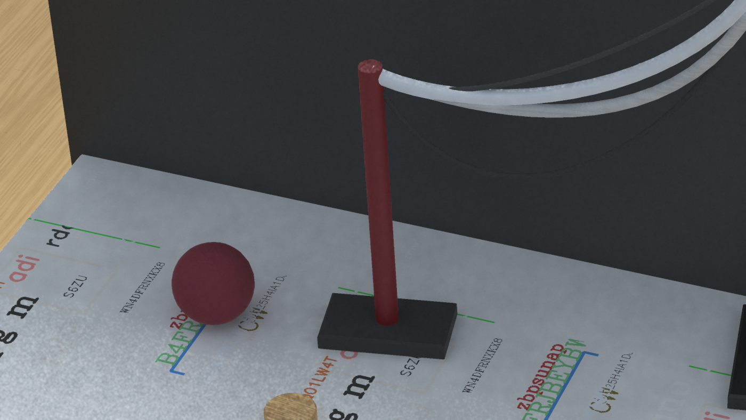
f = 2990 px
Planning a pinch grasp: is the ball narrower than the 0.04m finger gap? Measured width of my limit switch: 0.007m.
nope
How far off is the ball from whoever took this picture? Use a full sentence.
The range from the camera to the ball is 2.36m.
